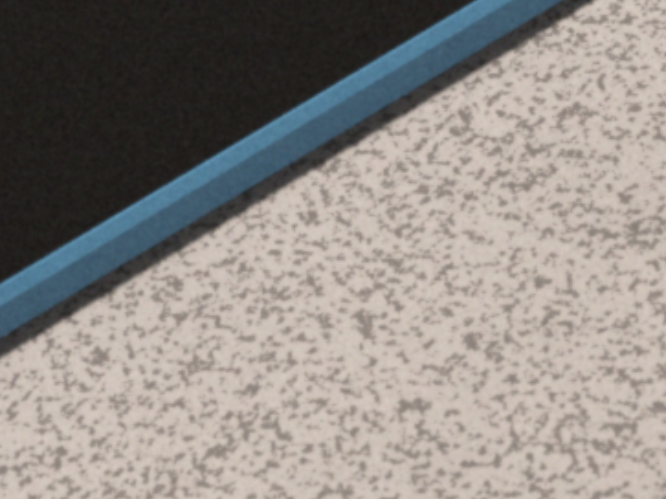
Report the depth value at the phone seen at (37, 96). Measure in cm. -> 45.5 centimetres
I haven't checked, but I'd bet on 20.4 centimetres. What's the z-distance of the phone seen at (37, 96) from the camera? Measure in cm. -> 45.5 centimetres
